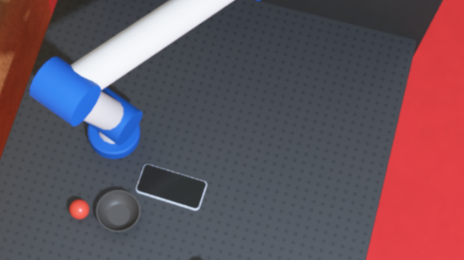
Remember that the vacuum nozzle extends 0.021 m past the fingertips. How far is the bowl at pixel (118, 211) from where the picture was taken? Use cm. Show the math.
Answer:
Real size ~ 9.4 cm
Opposite edges: (96, 211), (139, 211)
Size in pixels = 139 - 96 = 43 px
Focal length ~ 1000 px
Depth = focal length * real size / size in pixels = 1000 * 9.4 / 43 = 218.6 cm
